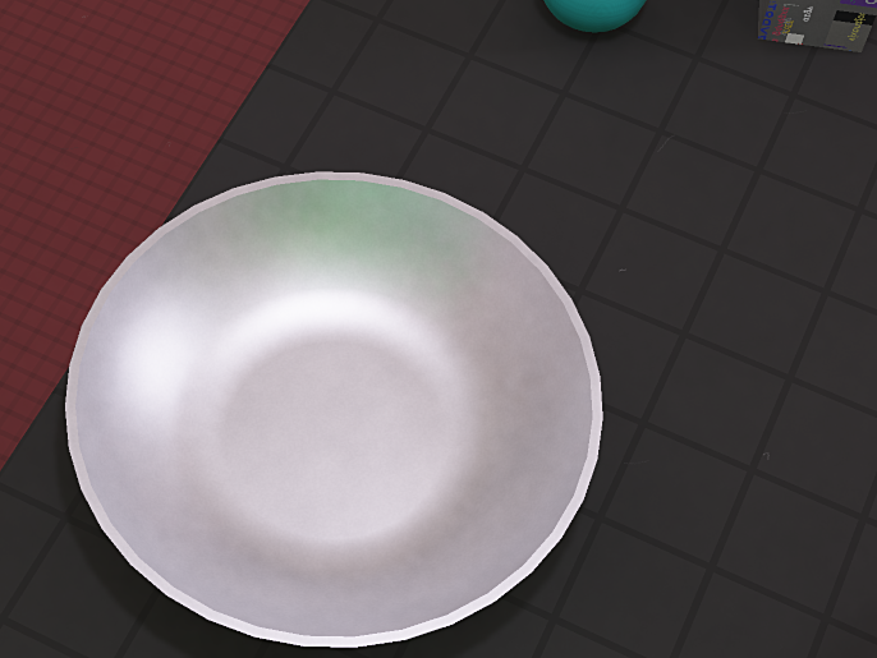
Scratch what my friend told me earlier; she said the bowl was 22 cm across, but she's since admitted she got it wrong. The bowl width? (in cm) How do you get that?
Depth ≈ 54.2 cm
Opposite edges: (65, 401), (602, 417)
Size in pixels = √((602 − 65)² + (417 − 401)²) = 537 px
Focal length ≈ 1850 px
True size = depth × size in pixels ÷ focal length = 54.2 × 537 ÷ 1850 = 15.7 cm
